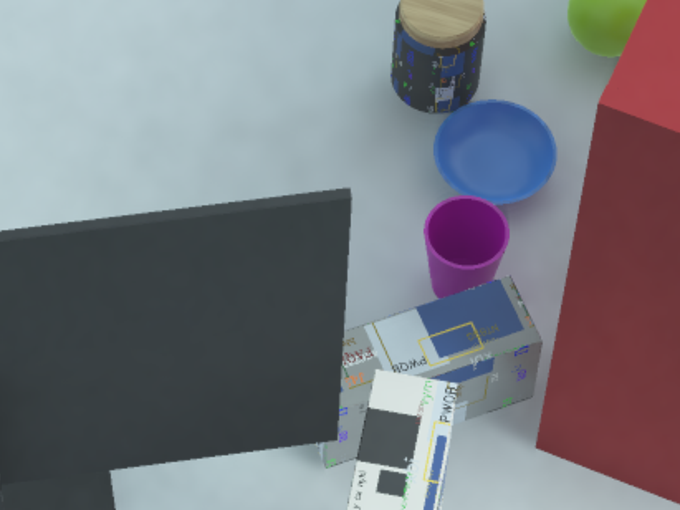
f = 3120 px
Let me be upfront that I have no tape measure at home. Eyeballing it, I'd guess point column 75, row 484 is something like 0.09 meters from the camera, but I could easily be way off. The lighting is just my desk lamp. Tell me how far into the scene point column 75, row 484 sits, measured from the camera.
Estimated at 2.37 meters.

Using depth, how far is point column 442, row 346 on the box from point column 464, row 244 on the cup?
About 0.15 meters, straight-line.

